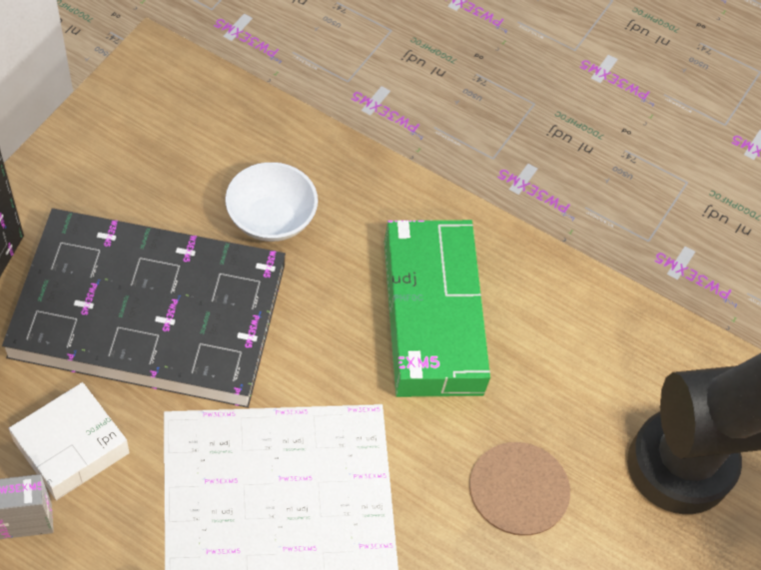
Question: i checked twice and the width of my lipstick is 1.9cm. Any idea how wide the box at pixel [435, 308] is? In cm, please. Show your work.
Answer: Distance from the camera ~ 119.2 cm
Opposite edges: (390, 311), (482, 304)
Size in pixels = sqrt((482 - 390)**2 + (311 - 304)**2) = 92 px
Focal length ~ 1240 px
Actual size = distance from the camera * size in pixels / focal length = 119.2 * 92 / 1240 = 8.8 cm
